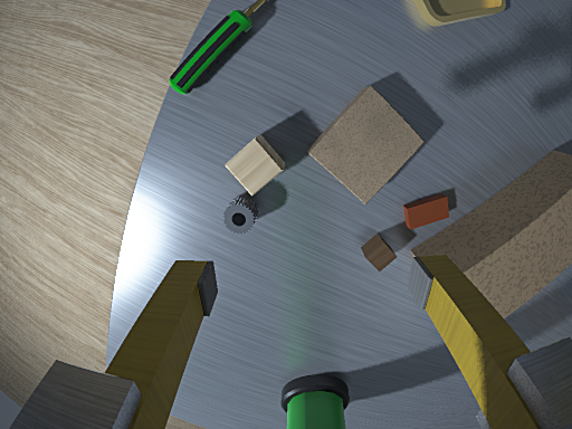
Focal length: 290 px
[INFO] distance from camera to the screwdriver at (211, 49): 0.182 m
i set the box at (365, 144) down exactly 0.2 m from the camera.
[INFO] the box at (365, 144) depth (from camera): 0.2 m
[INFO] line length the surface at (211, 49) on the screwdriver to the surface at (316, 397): 0.365 m
